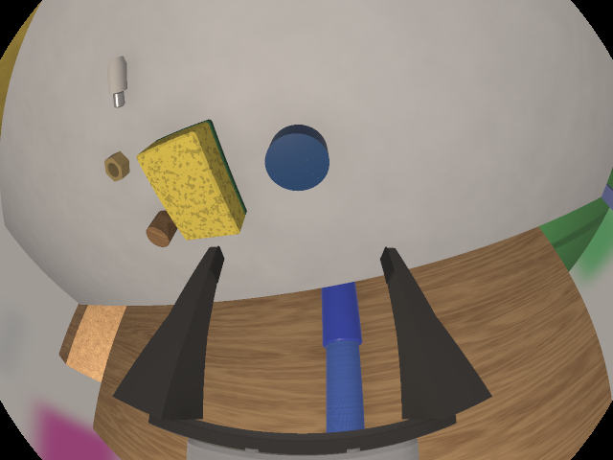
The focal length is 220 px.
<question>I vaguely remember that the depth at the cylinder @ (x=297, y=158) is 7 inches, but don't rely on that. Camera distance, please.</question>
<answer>5.6 inches</answer>
